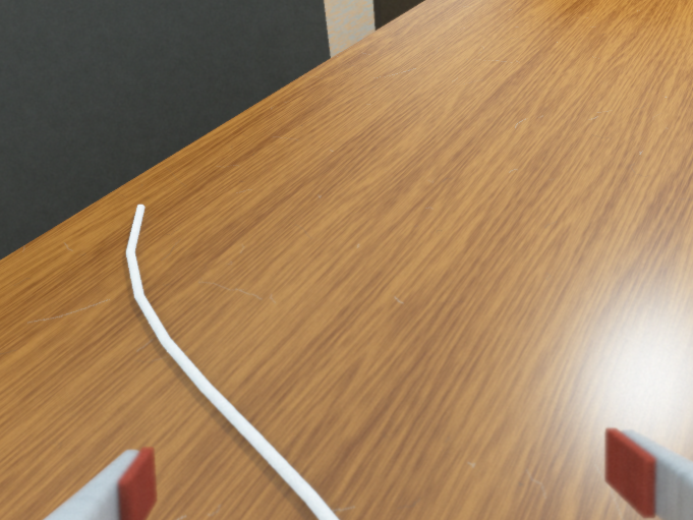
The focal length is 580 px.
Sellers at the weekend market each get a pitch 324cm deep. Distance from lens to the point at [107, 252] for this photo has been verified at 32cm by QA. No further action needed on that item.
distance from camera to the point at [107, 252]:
32cm
